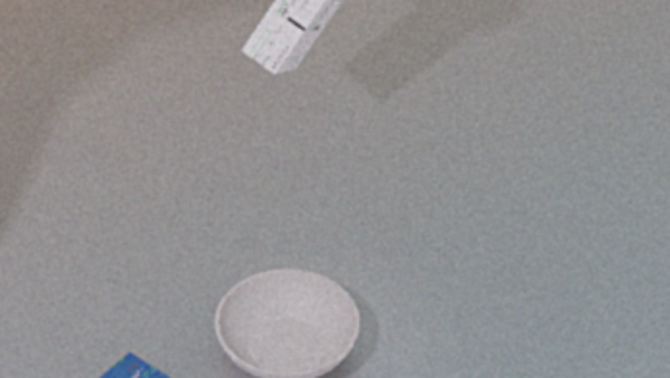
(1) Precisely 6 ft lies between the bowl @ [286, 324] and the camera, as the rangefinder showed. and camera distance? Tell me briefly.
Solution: The range from the camera to the bowl @ [286, 324] is 6 ft.
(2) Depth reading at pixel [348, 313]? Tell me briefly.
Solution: Seen from the camera, pixel [348, 313] lies at a depth of 5.9 ft.
